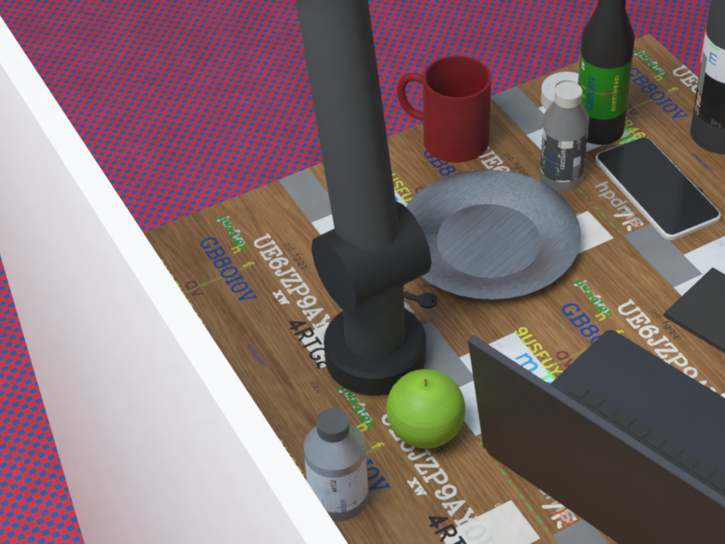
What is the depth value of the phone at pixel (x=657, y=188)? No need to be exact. 70 in
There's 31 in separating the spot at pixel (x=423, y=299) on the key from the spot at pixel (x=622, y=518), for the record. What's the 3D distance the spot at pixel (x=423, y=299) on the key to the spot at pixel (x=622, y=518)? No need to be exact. 31 in
